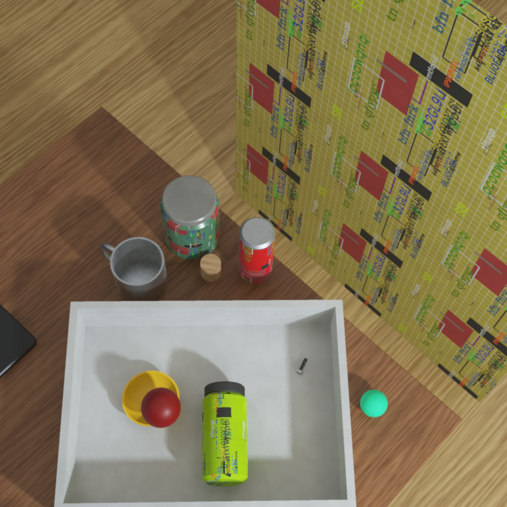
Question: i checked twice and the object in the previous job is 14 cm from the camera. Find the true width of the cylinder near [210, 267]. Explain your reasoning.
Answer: Depth ≈ 134.7 cm
Edge pixels: (201, 267), (220, 267)
Size in the image = 220 - 201 = 19 px
Focal length ≈ 870 px
Real size = depth × size in the image / focal length = 134.7 × 19 / 870 = 2.9 cm
